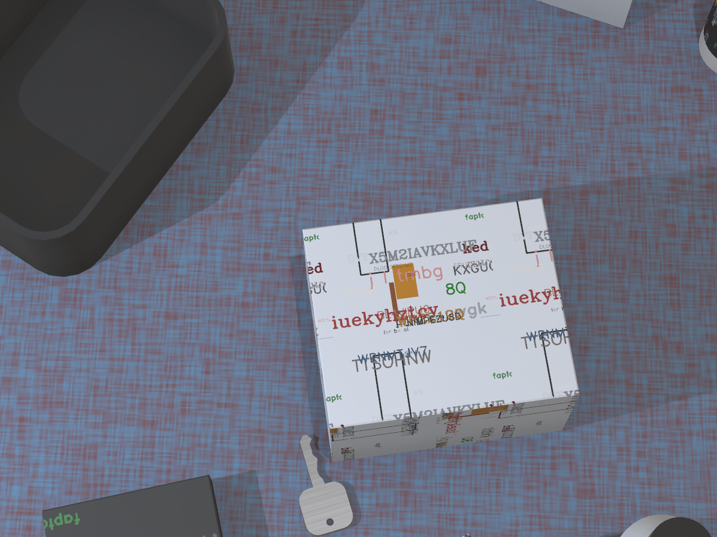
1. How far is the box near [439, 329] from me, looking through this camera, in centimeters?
Approx. 83.6 centimeters.
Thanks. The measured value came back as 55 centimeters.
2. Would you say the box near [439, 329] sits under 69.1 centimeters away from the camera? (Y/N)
Y.
